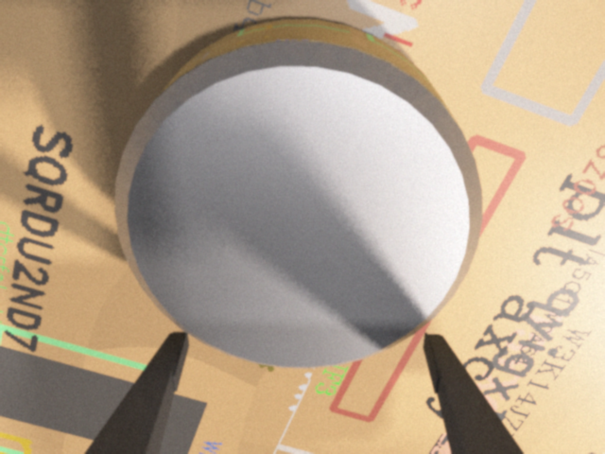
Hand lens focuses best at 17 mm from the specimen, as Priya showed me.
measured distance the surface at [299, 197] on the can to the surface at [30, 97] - 81 mm
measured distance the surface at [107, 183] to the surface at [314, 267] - 69 mm
